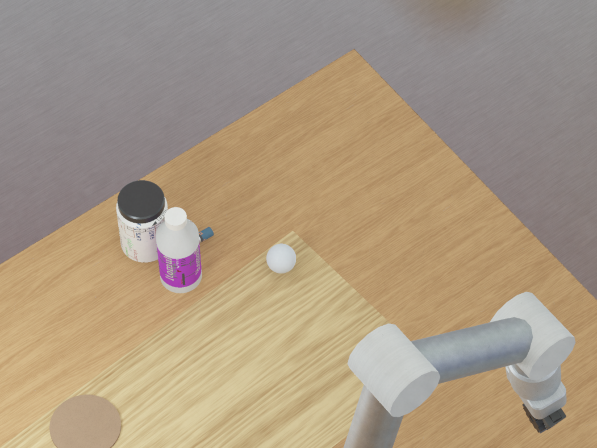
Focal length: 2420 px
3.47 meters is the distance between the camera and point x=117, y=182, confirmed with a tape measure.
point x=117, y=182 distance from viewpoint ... 3.47 meters
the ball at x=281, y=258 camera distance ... 2.61 meters
